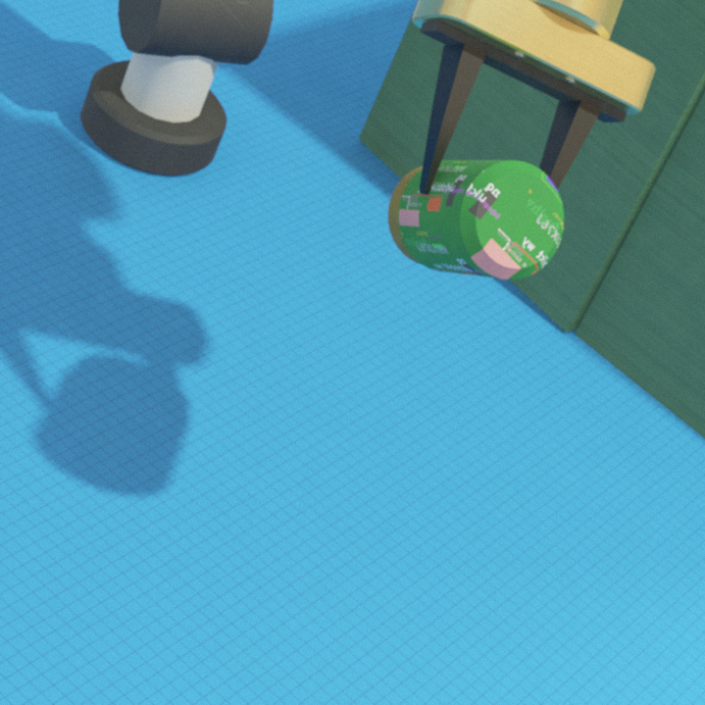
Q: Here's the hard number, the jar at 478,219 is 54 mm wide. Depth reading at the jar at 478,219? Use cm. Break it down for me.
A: Real size ~ 5.4 cm (from the question)
Opposite edges: (473, 275), (477, 160)
Size in pixels = sqrt((477 - 473)**2 + (275 - 160)**2) = 115 px
Focal length ~ 1980 px
Depth = focal length * real size / size in pixels = 1980 * 5.4 / 115 = 93.0 cm
